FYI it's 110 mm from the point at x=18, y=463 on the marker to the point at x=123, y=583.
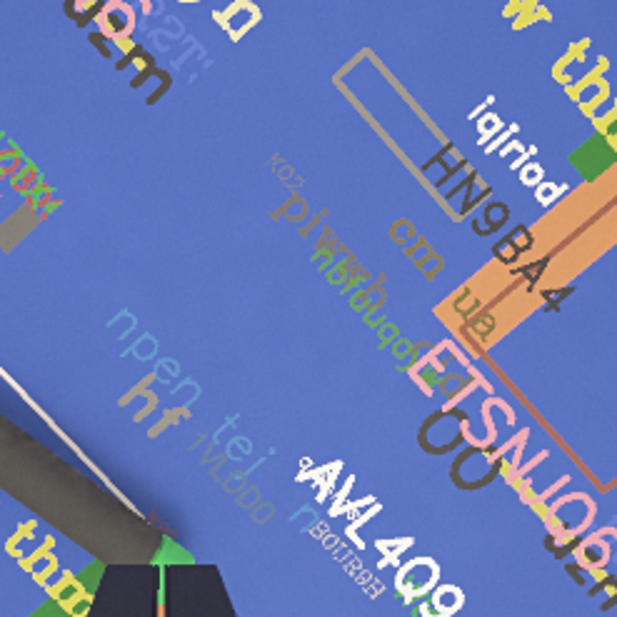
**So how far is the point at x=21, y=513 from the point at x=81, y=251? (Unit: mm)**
77 mm

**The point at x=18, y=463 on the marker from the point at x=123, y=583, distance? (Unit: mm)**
110 mm

